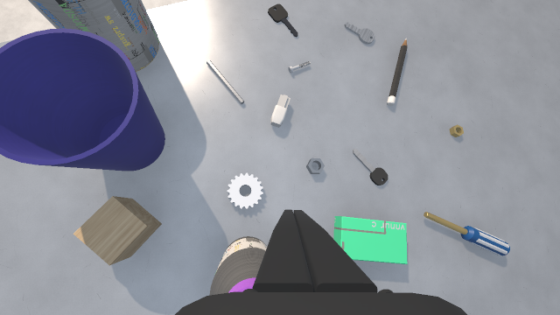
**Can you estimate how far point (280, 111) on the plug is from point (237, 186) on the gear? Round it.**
about 4 inches

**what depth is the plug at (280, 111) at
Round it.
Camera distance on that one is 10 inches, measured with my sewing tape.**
10 inches

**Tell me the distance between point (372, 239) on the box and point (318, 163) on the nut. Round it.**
about 4 inches

